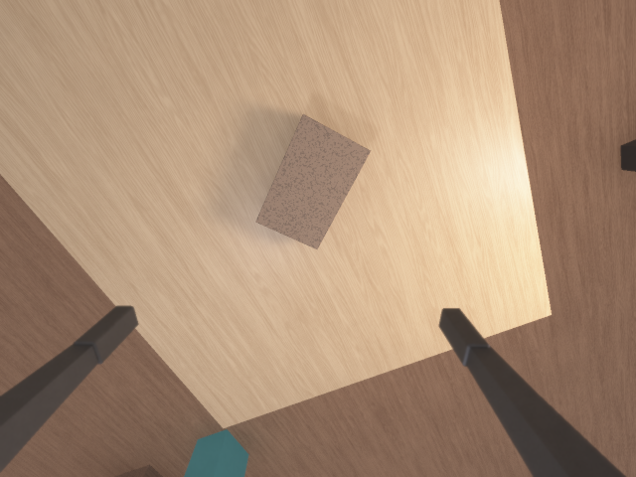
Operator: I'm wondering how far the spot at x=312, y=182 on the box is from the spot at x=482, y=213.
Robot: About 0.277 m apart.
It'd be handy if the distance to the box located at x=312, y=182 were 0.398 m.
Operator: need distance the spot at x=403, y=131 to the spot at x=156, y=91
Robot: About 0.338 m, straight-line.
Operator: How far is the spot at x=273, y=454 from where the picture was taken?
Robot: Estimated at 1.767 m.
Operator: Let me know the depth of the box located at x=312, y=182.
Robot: Around 0.368 m.
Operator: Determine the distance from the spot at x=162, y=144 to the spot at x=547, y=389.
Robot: Straight line: 2.215 m.
